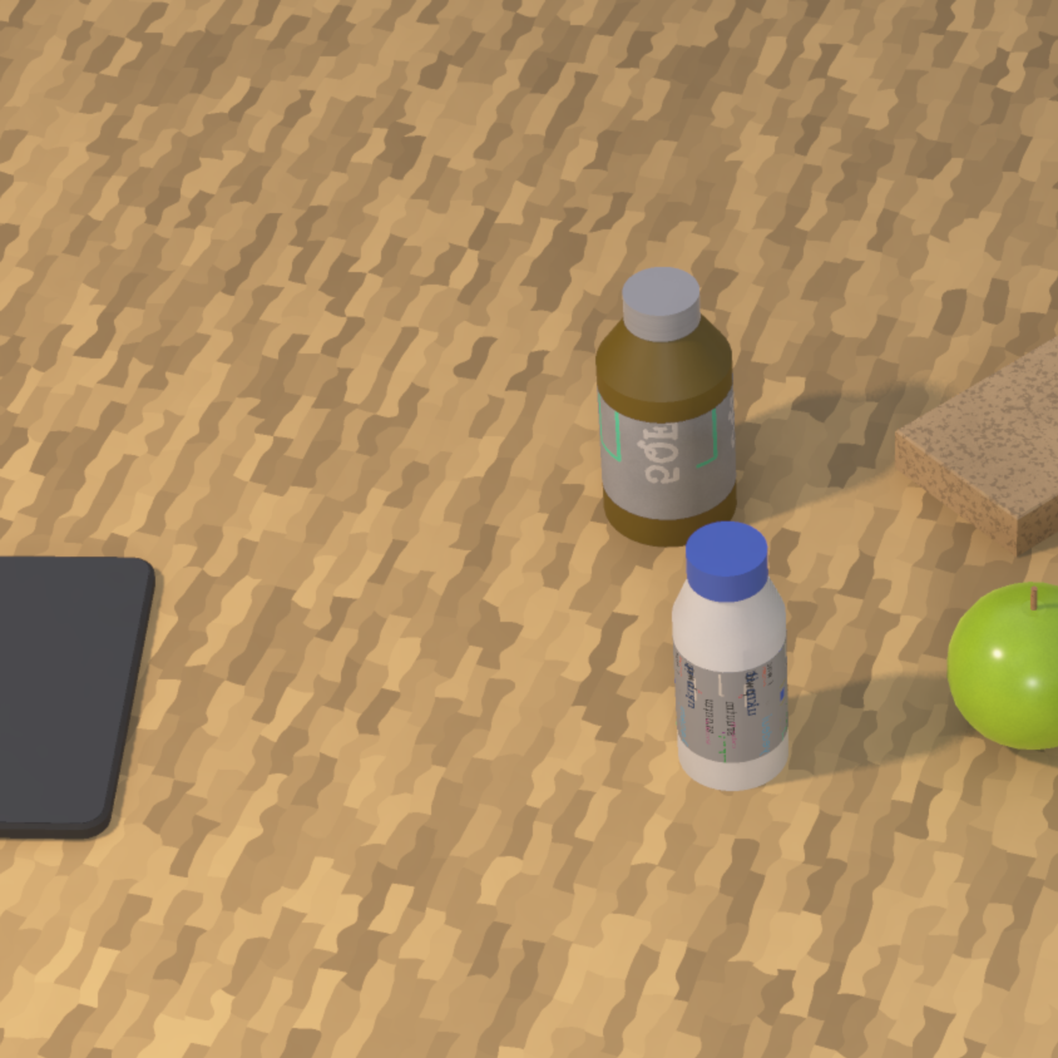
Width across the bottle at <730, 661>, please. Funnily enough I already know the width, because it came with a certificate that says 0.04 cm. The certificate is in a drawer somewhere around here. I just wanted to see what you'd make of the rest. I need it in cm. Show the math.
0.04 cm can't be right, so I'll go by the picture.
Distance from the camera: about 177.6 cm
Edge pixels: (673, 658), (786, 654)
Apparent span = sqrt((786 - 673)^2 + (658 - 654)^2) = 113 px
Focal length: about 4790 px
Actual span = distance from the camera * apparent span / focal length = 177.6 * 113 / 4790 = 4.2 cm
